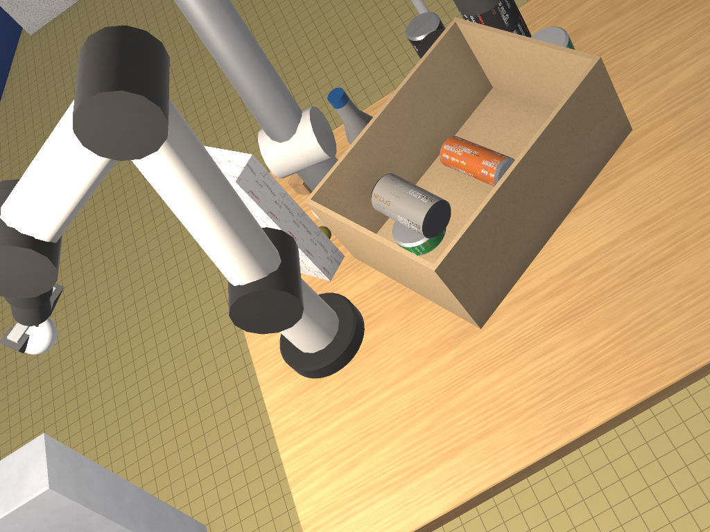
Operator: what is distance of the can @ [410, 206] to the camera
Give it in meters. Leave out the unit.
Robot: 1.54
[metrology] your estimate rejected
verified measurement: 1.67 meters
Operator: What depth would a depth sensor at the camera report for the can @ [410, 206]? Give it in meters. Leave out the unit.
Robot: 1.67
